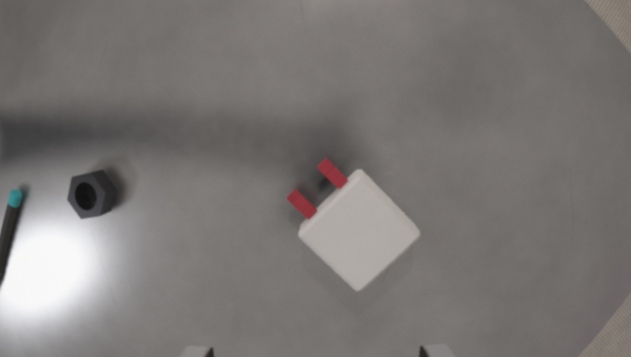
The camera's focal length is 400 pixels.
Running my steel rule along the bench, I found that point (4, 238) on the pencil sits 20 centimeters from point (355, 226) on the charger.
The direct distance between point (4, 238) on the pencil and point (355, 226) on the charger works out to 20 centimeters.
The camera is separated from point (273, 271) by 18.5 centimeters.
